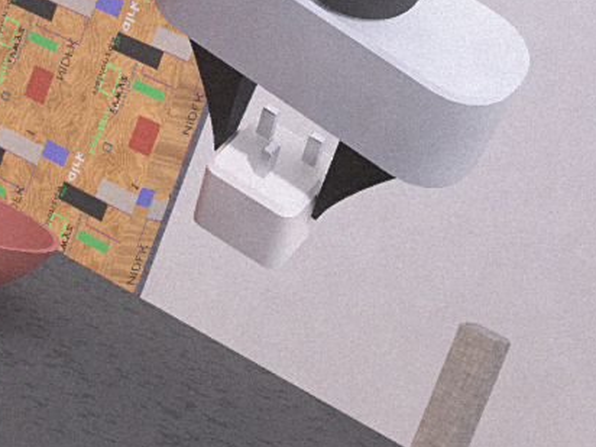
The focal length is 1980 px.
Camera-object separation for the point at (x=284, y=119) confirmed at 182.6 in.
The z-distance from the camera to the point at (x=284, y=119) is 182.6 in.
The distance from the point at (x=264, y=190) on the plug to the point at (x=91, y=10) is 57.4 in.
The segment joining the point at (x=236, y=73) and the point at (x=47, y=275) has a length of 7 in.
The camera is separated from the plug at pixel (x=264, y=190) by 30.1 in.
